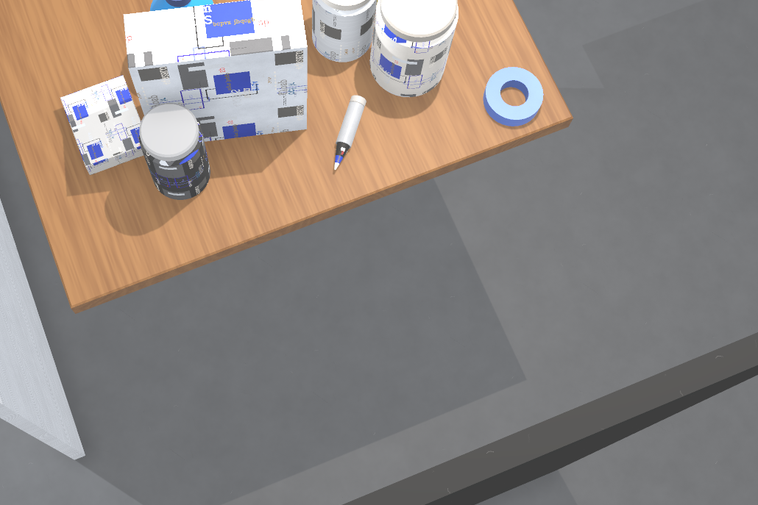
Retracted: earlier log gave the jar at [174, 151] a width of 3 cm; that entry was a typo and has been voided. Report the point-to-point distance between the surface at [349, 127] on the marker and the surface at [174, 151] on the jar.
~22 cm
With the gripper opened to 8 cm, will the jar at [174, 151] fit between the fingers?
Yes
